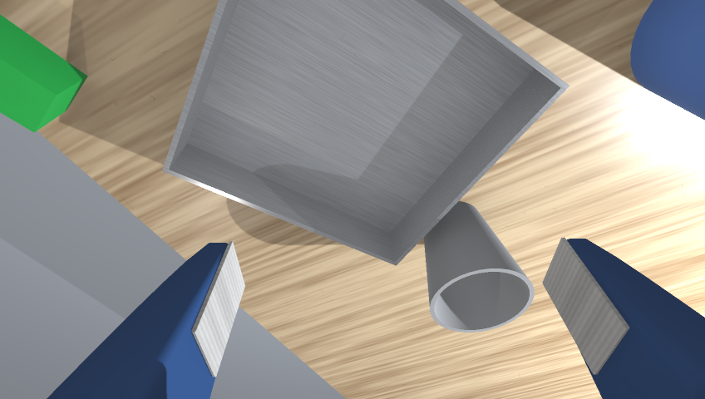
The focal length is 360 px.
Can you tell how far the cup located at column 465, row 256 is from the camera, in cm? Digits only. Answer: 23.3
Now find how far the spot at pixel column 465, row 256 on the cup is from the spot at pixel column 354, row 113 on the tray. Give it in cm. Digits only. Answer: 11.9
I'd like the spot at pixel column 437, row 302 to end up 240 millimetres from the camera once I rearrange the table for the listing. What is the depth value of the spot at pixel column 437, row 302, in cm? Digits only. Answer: 26.1
